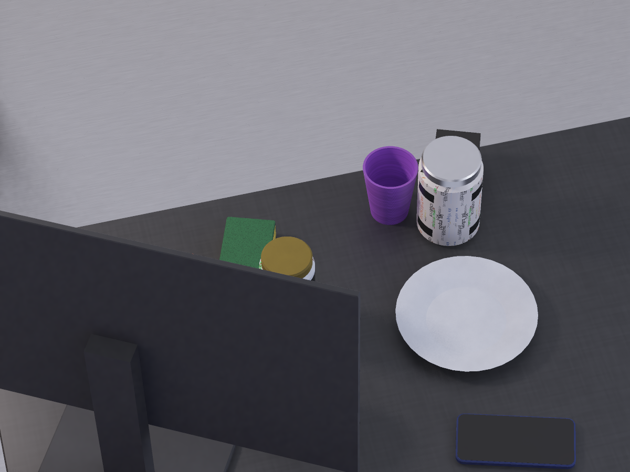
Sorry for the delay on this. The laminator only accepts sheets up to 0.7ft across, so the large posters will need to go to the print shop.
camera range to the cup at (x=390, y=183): 9.6ft
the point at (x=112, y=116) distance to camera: 13.6ft
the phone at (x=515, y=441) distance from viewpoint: 8.8ft
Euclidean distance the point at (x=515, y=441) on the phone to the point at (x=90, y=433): 1.7ft
